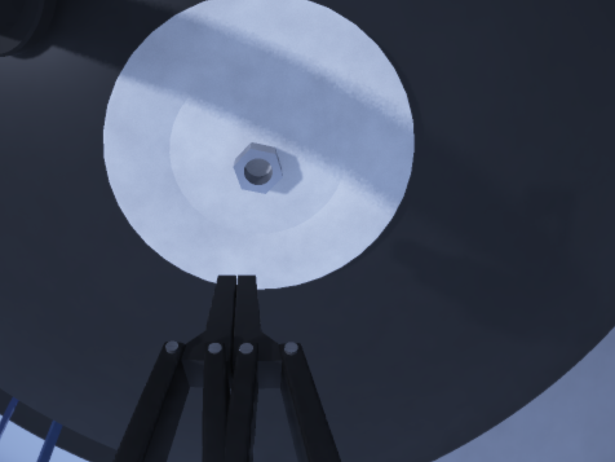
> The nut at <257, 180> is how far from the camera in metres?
Roughly 0.25 meters from the viewpoint.
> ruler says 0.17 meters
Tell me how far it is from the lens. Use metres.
The camera is 0.17 meters from the nut at <257, 180>.
